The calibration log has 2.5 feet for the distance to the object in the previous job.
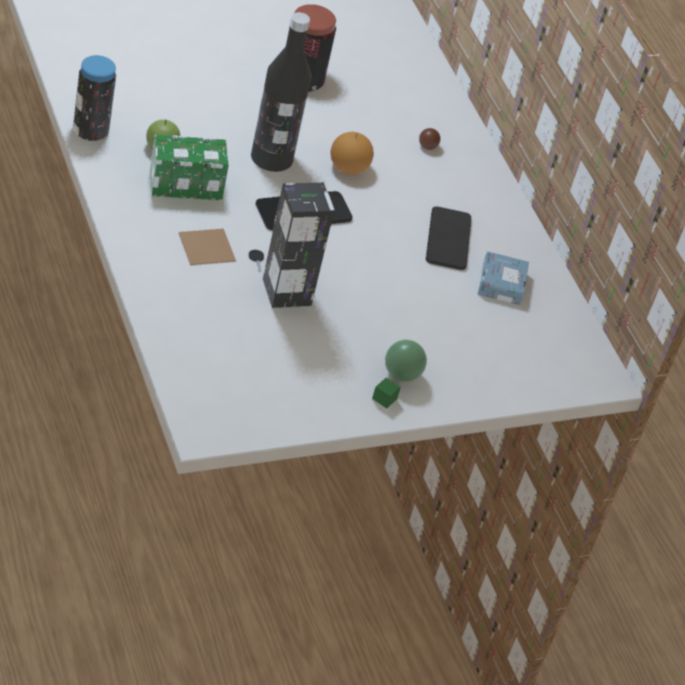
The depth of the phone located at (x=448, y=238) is 11 feet.
